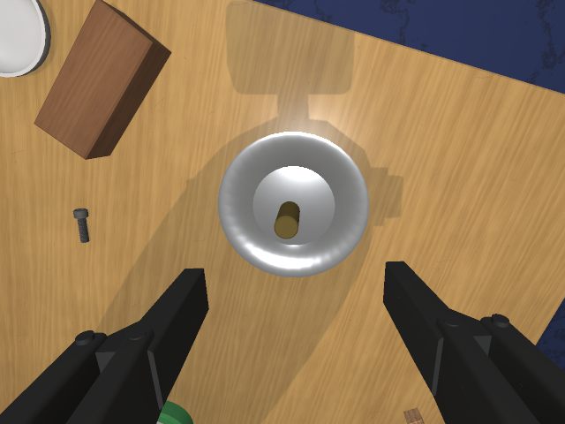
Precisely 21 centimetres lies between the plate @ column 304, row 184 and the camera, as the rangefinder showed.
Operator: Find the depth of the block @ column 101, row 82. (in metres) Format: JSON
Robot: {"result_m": 0.18}
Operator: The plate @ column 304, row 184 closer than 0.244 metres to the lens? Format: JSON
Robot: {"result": true}
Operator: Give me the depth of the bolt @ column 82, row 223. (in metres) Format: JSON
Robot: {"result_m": 0.231}
